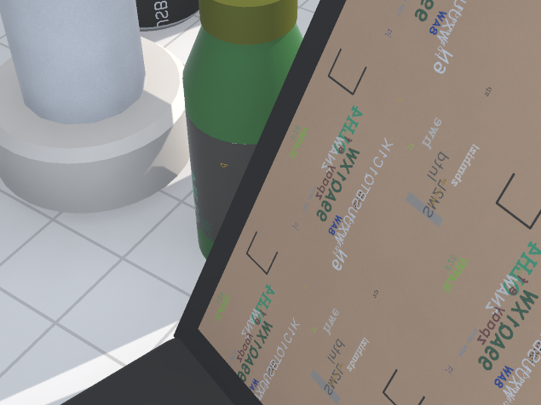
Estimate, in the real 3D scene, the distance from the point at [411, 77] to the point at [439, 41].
approx 12 mm

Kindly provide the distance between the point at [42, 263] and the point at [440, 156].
I get 177 mm.

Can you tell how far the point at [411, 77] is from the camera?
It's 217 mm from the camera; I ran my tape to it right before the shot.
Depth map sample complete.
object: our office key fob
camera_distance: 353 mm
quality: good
217 mm, going by the figure you gave.

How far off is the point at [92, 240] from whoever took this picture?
That's 335 mm.

